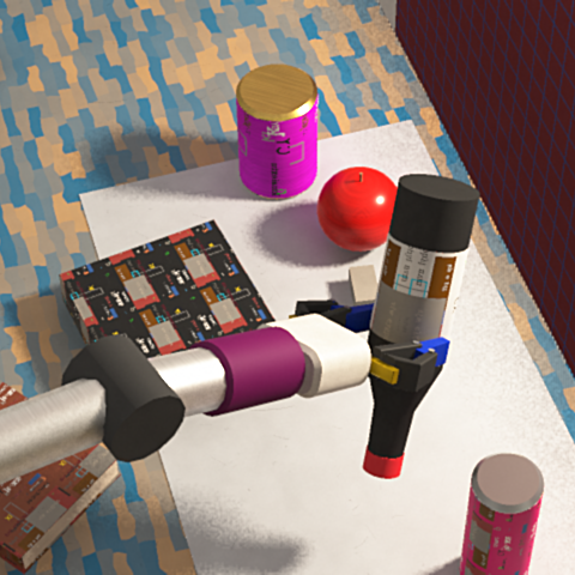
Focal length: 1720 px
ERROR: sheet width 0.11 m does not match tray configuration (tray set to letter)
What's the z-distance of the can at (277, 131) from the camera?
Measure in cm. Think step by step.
Physical size ≈ 12.5 cm
Edge pixels: (276, 64), (276, 198)
Size in pixels = 198 - 64 = 134 px
Depth = focal length * physical size / size in pixels = 1720 * 12.5 / 134 = 160.4 cm
